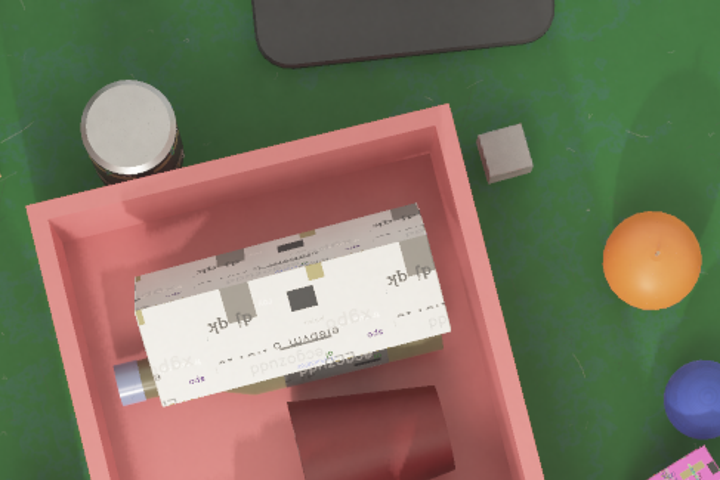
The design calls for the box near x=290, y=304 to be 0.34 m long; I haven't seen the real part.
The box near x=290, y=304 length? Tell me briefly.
About 0.2 m, I think.
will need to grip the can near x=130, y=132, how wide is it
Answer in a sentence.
It measures about 0.07 m.
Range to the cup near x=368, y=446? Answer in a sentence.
The cup near x=368, y=446 sits about 2.15 m away.
